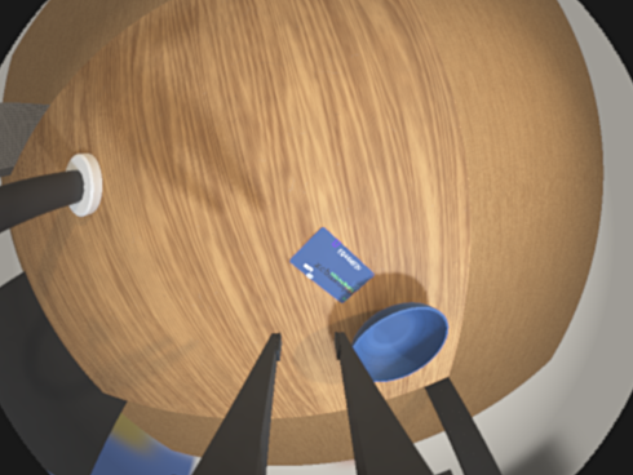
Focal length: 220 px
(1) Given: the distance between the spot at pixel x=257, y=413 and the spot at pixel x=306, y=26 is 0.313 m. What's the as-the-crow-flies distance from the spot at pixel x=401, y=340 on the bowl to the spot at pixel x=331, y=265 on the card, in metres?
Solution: roughly 0.166 m
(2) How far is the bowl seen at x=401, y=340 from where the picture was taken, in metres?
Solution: roughly 0.284 m
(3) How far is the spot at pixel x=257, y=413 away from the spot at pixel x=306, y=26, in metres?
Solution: 0.313 m
